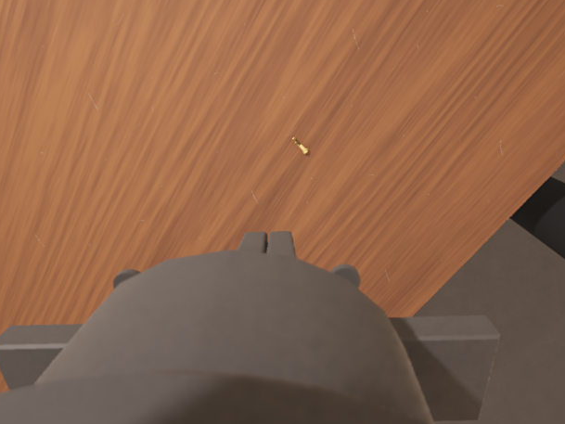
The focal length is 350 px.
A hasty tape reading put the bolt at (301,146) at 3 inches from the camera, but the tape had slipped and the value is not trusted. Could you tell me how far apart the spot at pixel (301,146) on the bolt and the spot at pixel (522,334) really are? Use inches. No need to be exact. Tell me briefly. Estimated: 66 inches.
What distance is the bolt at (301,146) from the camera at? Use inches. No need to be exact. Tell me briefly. Maybe 16 inches.
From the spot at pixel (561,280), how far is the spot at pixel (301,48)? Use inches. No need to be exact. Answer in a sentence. My estimate is 64 inches.
